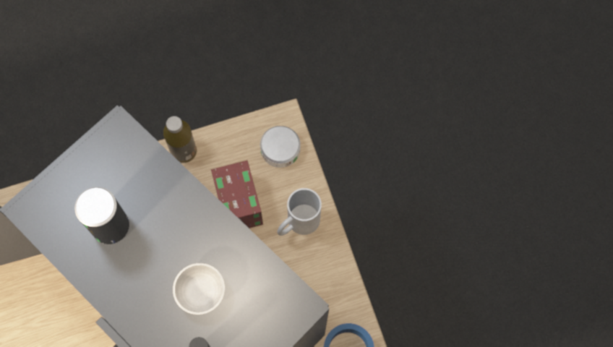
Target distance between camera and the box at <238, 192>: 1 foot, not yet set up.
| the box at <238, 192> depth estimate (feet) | 6 |
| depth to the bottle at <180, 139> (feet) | 6 |
